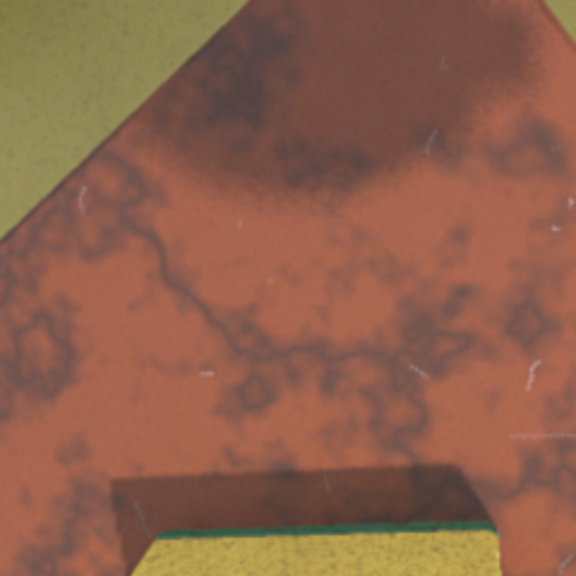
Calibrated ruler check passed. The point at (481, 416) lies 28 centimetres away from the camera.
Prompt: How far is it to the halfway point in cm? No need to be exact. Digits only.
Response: 14

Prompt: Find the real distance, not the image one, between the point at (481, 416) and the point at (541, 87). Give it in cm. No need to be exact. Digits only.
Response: 9

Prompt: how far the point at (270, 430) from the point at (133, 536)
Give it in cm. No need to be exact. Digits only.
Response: 6

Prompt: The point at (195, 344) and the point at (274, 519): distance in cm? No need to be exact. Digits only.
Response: 6

